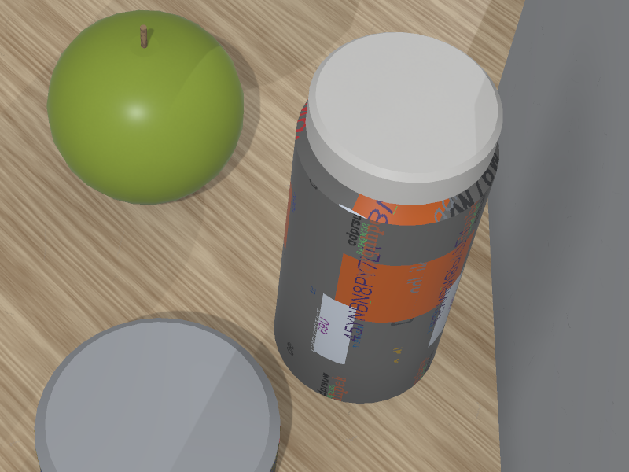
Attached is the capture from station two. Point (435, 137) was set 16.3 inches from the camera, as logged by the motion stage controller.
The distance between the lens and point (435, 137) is 16.3 inches.
